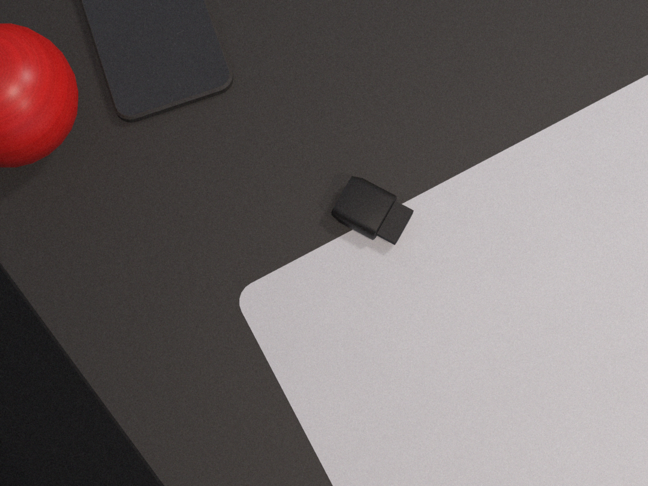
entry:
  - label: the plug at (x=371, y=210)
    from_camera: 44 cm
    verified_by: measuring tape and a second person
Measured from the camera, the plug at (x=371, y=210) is 44 cm away.
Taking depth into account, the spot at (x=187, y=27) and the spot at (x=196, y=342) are 16 cm apart.
